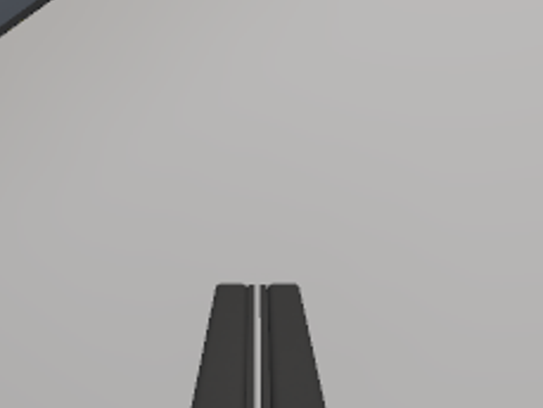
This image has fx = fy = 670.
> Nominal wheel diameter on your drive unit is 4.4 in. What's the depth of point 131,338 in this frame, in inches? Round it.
~6 in
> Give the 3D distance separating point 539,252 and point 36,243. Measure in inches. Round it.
~4 in
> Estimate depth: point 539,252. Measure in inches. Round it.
~5 in
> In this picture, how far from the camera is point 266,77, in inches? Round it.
~5 in
